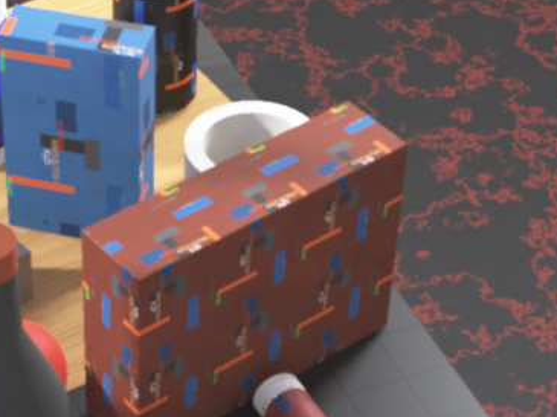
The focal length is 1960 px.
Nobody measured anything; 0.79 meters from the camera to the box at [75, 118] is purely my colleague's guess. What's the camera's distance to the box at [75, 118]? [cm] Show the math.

Real size ≈ 10.6 cm
Opposite edges: (3, 121), (153, 121)
Apparent size = 153 - 3 = 150 px
Distance = focal length × real size / apparent size = 1960 × 10.6 / 150 = 138.5 cm
